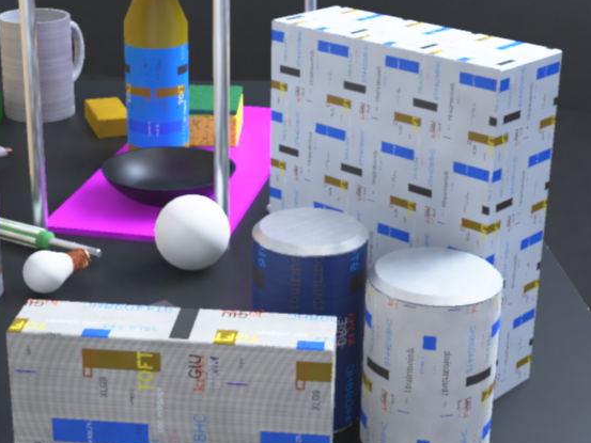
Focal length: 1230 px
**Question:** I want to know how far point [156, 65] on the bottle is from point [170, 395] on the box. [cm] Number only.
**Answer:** 53.7

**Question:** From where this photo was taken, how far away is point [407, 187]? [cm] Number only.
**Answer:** 73.2

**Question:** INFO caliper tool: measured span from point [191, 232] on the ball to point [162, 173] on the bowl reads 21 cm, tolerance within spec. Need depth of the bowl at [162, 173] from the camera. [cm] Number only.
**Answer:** 111.3

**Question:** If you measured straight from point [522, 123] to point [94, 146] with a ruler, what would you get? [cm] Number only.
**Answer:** 61.6

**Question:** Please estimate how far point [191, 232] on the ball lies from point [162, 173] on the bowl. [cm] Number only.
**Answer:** 21

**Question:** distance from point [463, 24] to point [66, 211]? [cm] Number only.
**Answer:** 293.9

